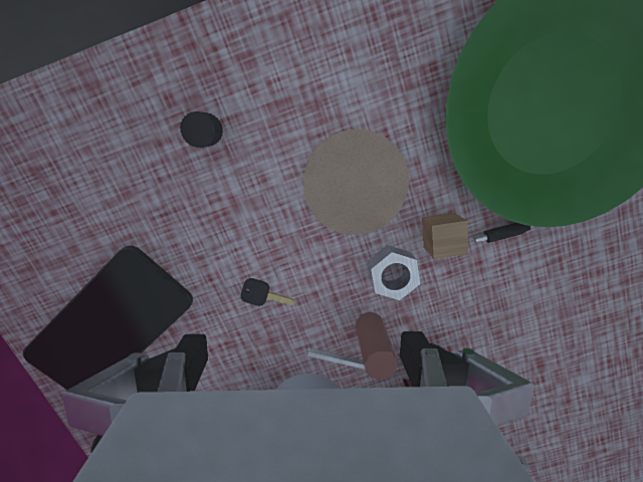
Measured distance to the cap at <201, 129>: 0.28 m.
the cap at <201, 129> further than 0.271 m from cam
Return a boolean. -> True
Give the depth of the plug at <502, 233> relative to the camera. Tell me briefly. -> Depth: 0.327 m.
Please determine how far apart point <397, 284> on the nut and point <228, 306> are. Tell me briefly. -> I get 0.161 m.
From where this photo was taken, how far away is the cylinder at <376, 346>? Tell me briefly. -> Depth: 0.303 m.
